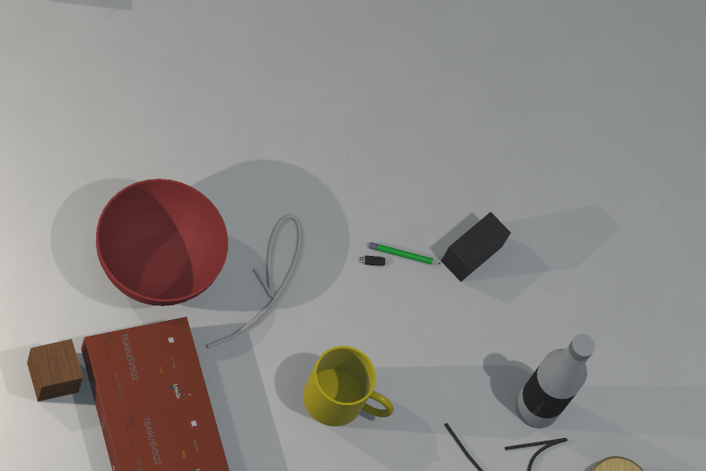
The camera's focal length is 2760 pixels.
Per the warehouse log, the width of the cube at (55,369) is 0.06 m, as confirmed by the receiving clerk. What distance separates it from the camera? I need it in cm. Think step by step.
Actual size = 6.0 cm (from the question)
Endpoints: (30, 376), (78, 364)
Size in the image = sqrt((78 - 30)**2 + (376 - 364)**2) = 49 px
Distance from the camera = focal length * actual size / size in the image = 2760 * 6.0 / 49 = 338.0 cm
